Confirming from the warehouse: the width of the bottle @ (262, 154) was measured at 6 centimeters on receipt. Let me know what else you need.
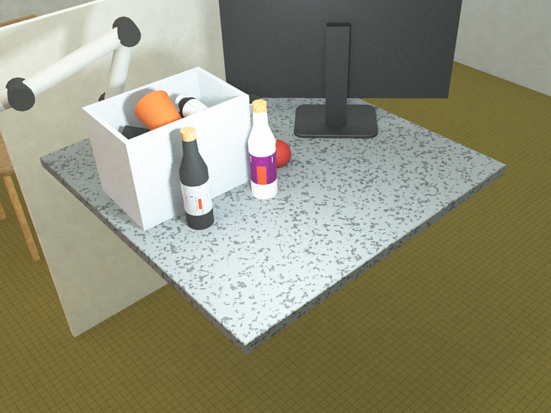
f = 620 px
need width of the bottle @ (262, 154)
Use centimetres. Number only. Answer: 6
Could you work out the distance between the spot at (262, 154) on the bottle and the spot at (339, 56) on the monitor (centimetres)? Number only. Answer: 38
